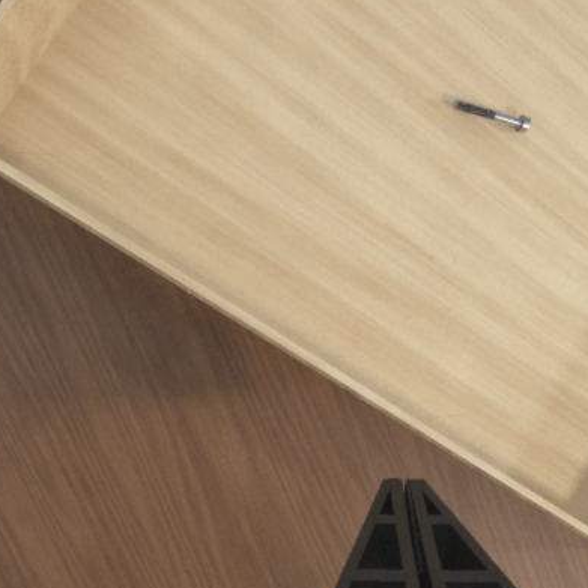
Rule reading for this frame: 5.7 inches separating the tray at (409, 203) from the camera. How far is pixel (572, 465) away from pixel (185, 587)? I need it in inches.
4.2
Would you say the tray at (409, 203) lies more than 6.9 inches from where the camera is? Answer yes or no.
no
